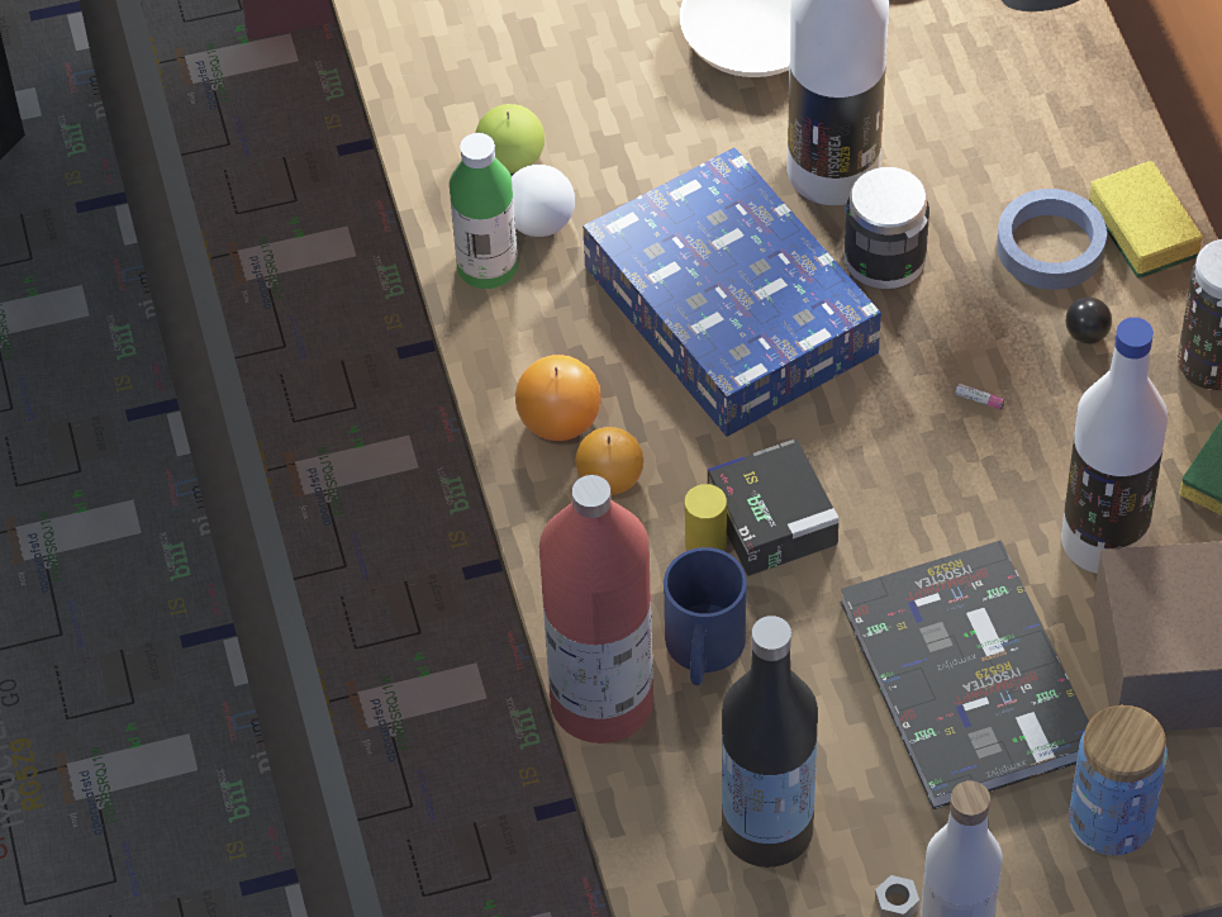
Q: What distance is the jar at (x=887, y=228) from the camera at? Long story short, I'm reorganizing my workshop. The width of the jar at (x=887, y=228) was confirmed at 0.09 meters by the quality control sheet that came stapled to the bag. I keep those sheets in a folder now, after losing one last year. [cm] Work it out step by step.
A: Actual span = 9.0 cm (given)
Edge pixels: (845, 227), (927, 227)
Span in the image = 927 − 845 = 82 px
Focal length ≈ 3690 px
Distance = focal length × actual span ÷ span in the image = 3690 × 9.0 ÷ 82 = 405.0 cm
